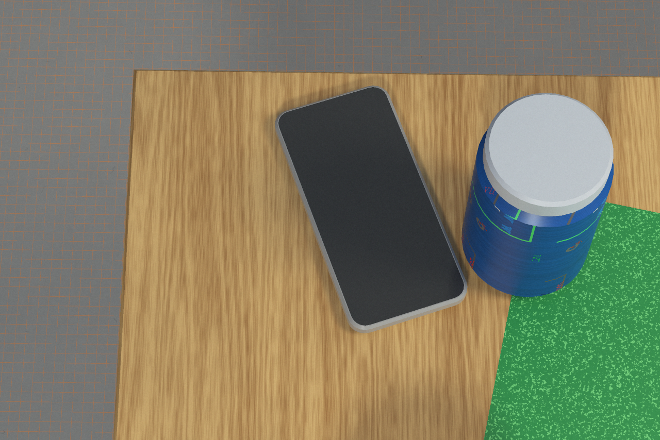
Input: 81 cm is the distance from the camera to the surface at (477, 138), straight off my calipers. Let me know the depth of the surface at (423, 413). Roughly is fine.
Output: 76 cm
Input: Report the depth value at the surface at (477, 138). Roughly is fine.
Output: 81 cm
